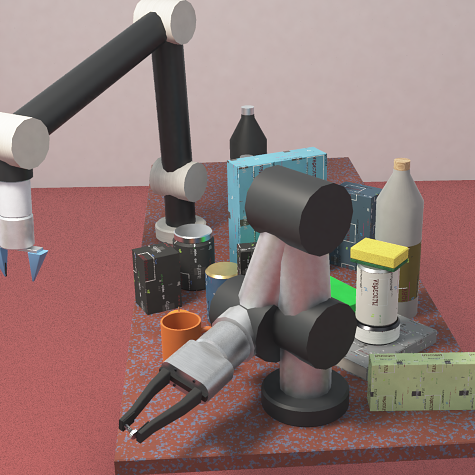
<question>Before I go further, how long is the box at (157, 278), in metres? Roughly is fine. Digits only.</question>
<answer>0.14</answer>
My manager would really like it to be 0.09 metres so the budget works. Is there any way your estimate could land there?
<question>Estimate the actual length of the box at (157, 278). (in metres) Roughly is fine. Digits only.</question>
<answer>0.14</answer>
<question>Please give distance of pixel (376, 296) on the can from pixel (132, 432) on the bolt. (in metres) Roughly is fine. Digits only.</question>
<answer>0.53</answer>
